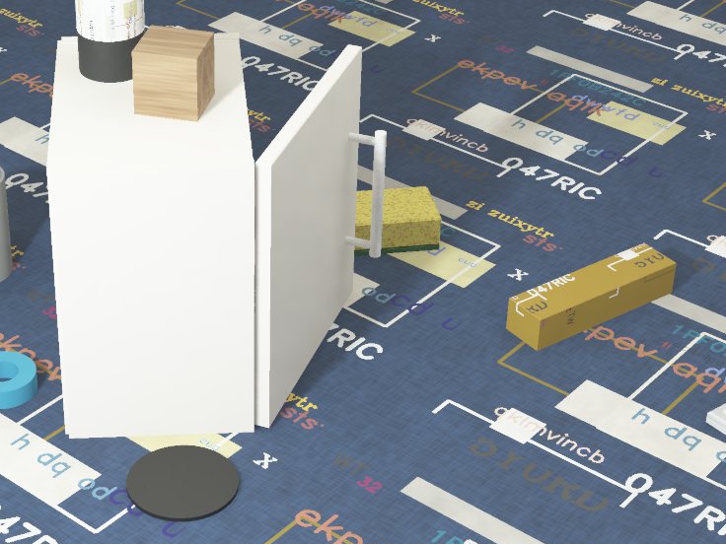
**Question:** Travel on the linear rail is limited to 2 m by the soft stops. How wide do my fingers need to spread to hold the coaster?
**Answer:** 0.1 m.

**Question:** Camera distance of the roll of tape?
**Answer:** 1.56 m.

